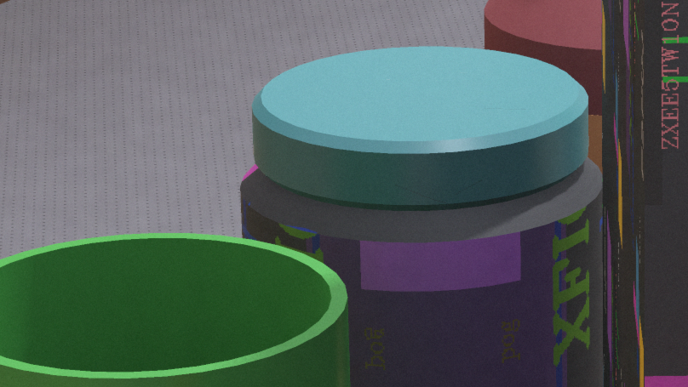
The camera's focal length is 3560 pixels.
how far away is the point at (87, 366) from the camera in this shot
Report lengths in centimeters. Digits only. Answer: 70.7
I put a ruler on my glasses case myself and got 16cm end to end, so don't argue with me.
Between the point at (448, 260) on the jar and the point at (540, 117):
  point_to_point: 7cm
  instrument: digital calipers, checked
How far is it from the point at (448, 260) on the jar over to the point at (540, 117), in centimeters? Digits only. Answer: 7
